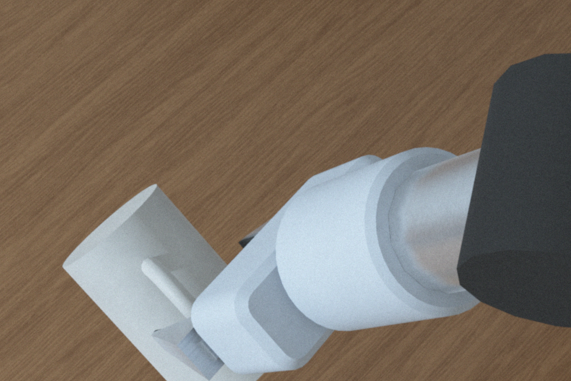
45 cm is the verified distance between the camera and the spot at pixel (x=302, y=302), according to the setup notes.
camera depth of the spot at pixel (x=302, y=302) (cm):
45
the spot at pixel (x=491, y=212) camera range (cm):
33
